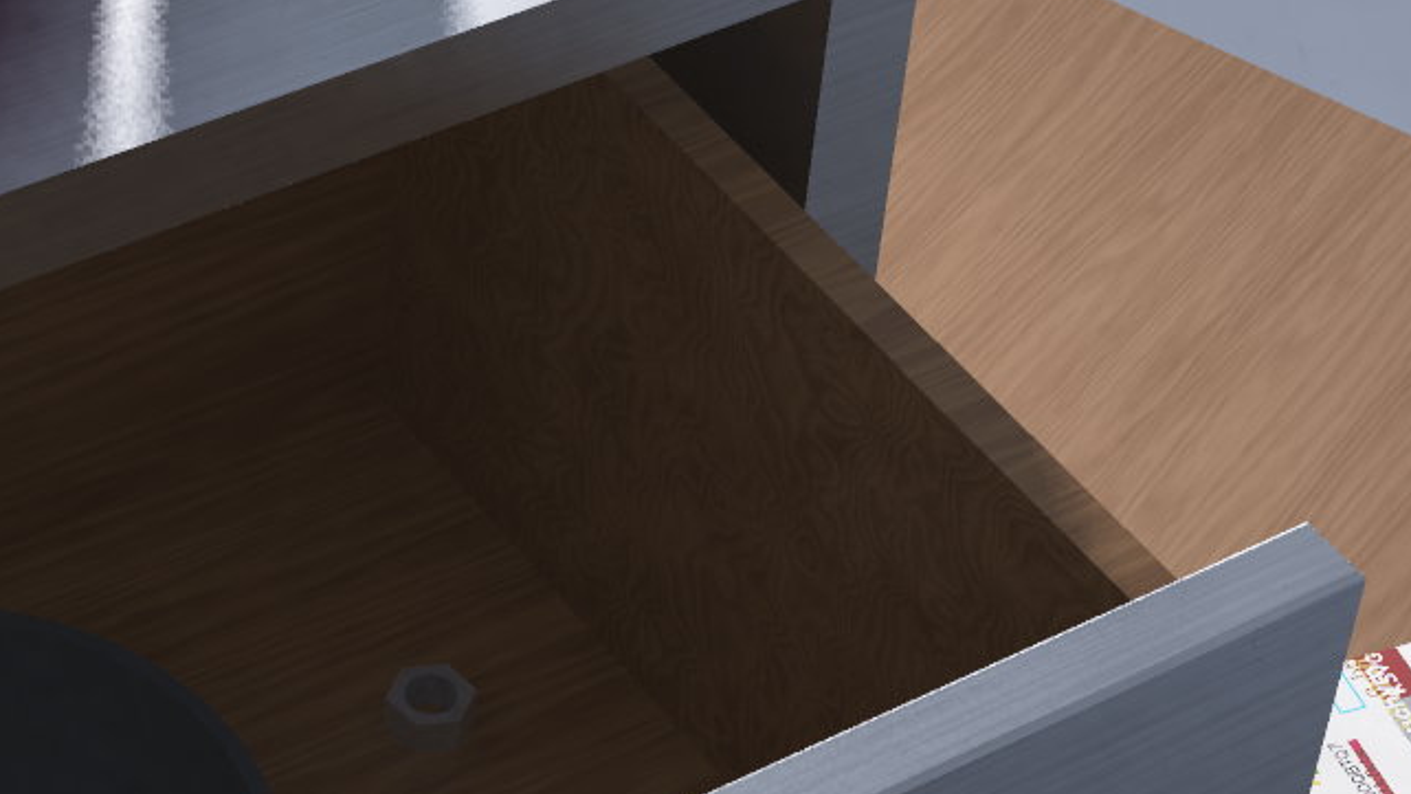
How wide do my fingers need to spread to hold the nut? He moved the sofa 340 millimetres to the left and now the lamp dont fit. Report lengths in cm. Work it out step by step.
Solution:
Depth ≈ 74.3 cm
Opposite edges: (385, 708), (473, 708)
Apparent size = 473 − 385 = 88 px
Focal length ≈ 4640 px
Actual size = depth × apparent size ÷ focal length = 74.3 × 88 ÷ 4640 = 1.4 cm
